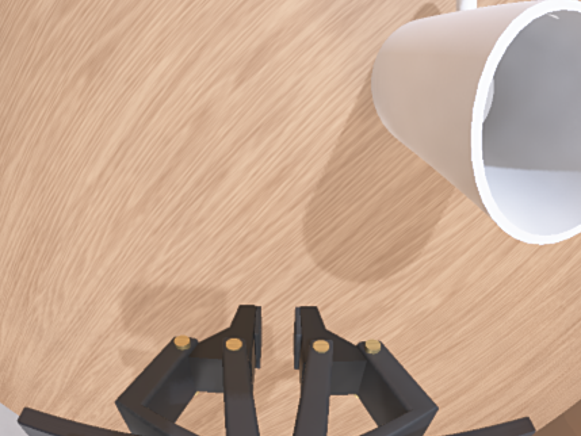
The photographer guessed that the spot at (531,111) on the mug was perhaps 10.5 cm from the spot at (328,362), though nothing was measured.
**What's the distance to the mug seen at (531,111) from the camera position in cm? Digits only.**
13.2

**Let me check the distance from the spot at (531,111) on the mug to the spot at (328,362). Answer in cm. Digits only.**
14.3

